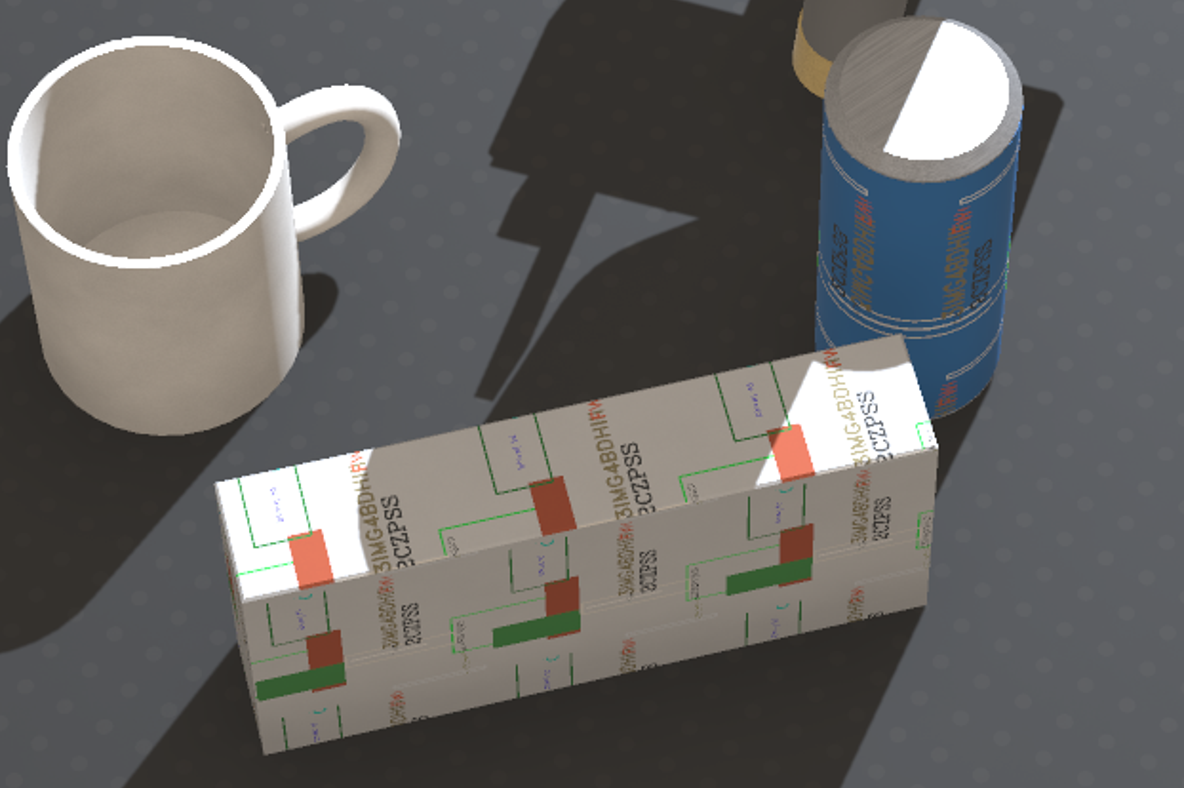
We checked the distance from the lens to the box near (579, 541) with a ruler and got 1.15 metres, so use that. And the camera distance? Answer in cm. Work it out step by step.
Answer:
Distance: about 115.0 cm (from the question)
There's nothing to calculate: the depth is 115.0 cm.
